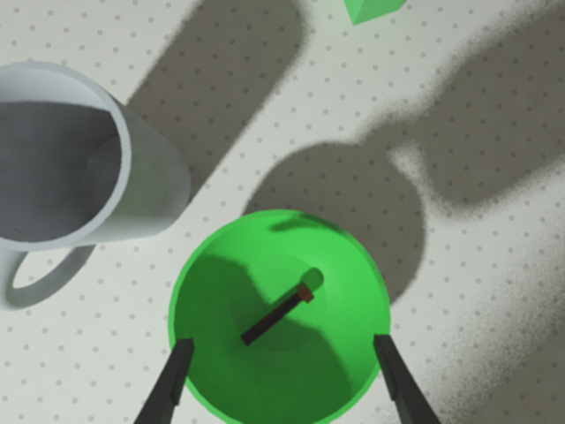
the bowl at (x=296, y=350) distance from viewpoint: 198 millimetres
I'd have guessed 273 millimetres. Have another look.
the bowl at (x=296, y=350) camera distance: 198 millimetres
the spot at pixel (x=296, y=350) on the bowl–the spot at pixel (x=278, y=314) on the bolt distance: 28 millimetres
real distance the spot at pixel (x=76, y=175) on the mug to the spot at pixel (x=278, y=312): 140 millimetres
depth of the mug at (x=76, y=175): 191 millimetres
